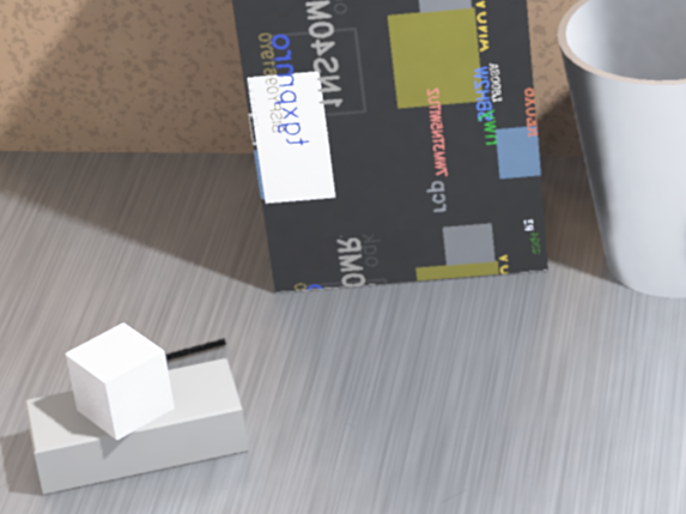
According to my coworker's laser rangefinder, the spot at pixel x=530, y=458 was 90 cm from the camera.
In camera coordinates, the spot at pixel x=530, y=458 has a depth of 90 cm.
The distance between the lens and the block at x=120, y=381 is 89.2 cm.
